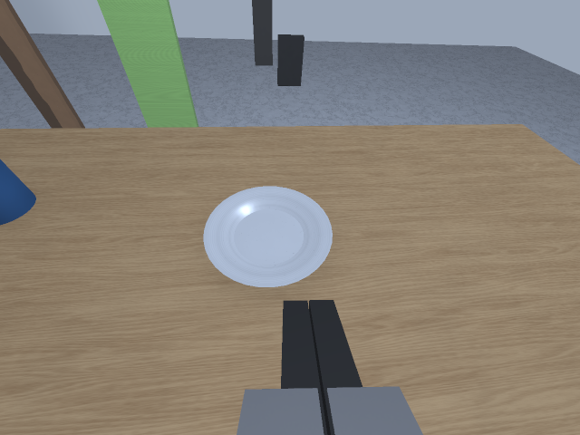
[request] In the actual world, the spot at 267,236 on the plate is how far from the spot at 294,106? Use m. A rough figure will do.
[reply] 2.42
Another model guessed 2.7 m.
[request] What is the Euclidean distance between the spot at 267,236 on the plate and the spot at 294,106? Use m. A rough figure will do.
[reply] 2.42
